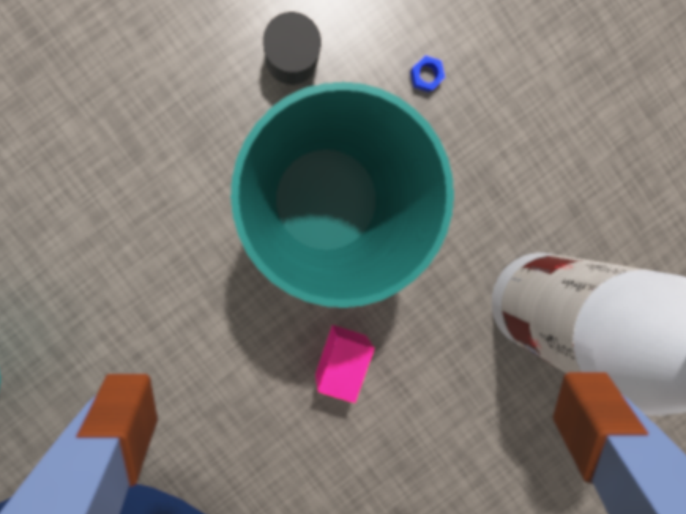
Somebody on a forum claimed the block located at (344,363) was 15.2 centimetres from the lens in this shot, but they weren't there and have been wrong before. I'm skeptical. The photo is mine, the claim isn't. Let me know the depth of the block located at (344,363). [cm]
Roughly 28.8 centimetres from the viewpoint.
